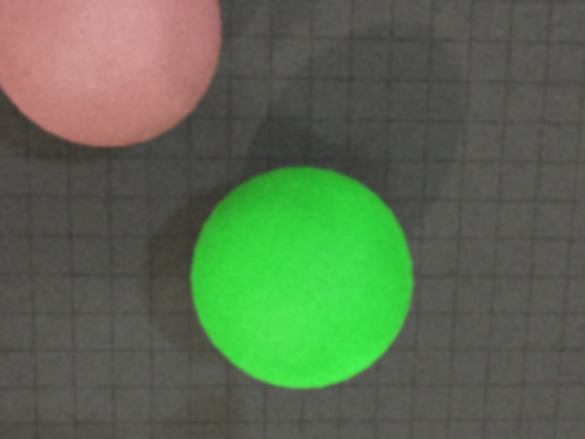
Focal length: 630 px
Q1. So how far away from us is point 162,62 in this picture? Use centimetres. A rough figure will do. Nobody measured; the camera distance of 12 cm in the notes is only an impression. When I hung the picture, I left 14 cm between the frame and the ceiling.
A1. 14 cm from the camera.

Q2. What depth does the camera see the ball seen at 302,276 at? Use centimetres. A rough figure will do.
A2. It's about 14 cm away.

